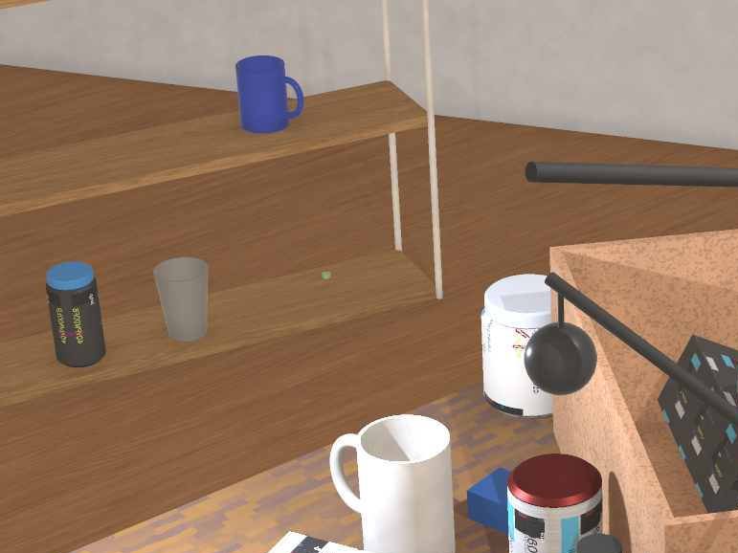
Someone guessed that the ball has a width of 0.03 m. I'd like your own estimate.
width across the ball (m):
0.04
